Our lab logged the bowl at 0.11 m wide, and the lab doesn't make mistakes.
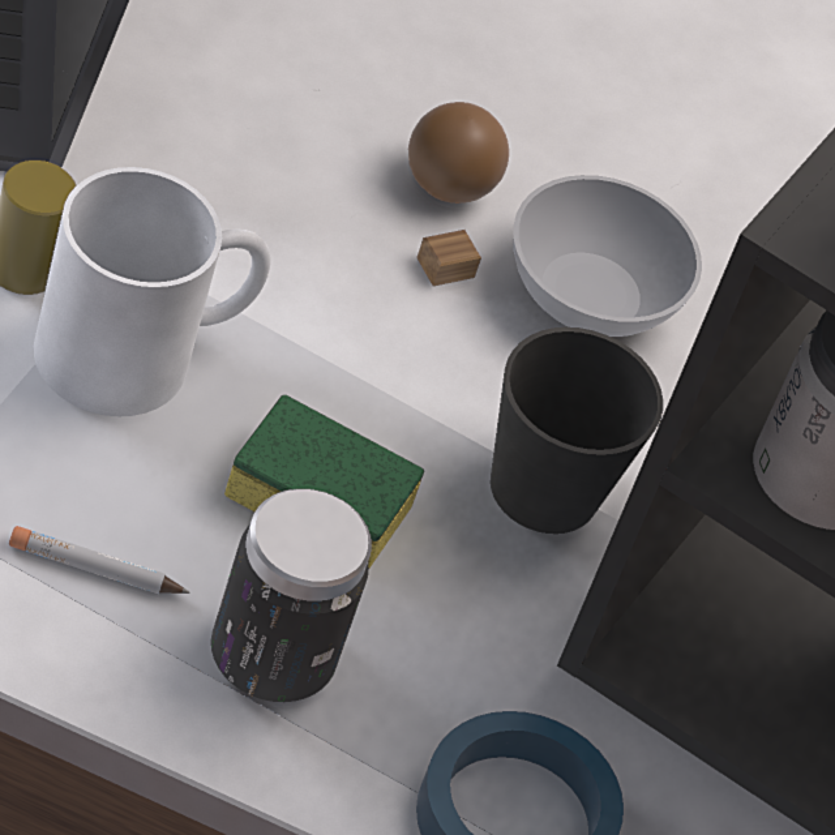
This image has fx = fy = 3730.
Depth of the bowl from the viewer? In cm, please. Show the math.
Physical span = 11.0 cm (from the question)
Edge pixels: (512, 234), (699, 277)
Span in pixels = √((699 - 512)² + (277 - 234)²) = 192 px
Depth = focal length · physical span / span in pixels = 3730 · 11.0 / 192 = 213.7 cm
